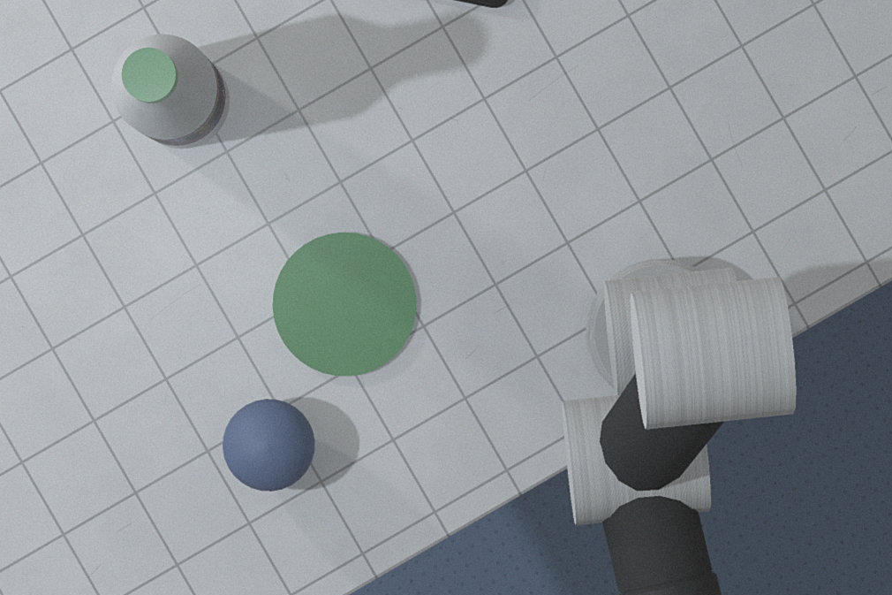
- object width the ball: 0.06 m.
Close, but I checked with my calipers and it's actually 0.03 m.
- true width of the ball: 0.03 m.
